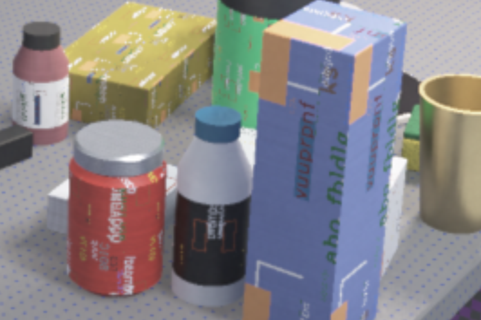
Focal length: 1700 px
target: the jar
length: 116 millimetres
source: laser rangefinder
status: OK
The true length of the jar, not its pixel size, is 116 millimetres.
